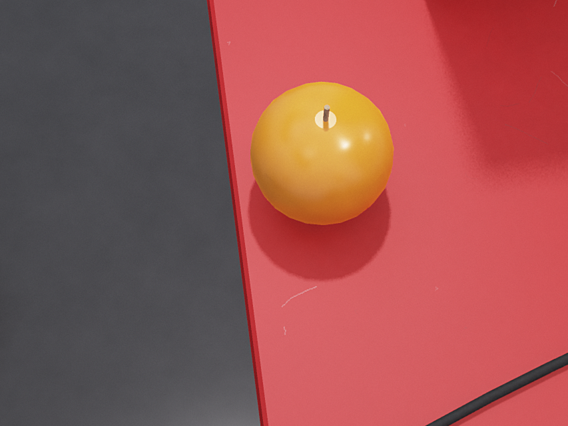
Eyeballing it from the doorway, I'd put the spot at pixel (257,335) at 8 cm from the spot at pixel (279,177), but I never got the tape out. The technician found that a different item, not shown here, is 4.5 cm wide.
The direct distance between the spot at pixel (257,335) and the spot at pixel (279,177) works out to 7 cm.
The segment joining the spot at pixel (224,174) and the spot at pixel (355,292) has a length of 91 cm.
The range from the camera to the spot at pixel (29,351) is 143 cm.
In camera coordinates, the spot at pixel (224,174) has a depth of 153 cm.
